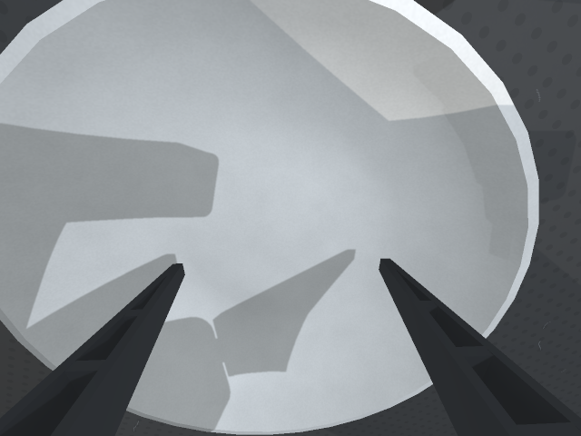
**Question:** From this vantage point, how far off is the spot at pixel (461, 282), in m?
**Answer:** 0.107

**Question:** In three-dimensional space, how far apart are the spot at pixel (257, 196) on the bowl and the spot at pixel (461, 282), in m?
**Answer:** 0.091

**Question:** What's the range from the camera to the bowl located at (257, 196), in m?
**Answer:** 0.111

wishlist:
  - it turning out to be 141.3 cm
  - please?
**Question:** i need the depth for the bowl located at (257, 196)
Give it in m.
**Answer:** 0.111

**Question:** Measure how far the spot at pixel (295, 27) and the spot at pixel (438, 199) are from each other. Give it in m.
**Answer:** 0.075

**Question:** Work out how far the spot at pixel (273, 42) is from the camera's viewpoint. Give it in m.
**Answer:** 0.068

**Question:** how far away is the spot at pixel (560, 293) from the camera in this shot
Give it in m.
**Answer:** 0.15

